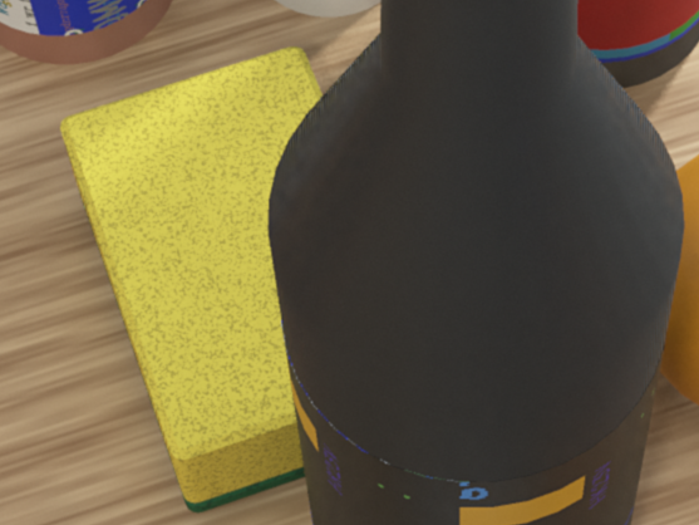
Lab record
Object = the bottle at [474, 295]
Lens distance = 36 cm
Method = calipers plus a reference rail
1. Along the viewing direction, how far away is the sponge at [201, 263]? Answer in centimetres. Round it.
55 cm
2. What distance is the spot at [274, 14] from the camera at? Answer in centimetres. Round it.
63 cm
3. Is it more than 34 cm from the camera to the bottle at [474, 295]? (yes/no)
yes
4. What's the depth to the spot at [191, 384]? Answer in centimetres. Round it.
53 cm
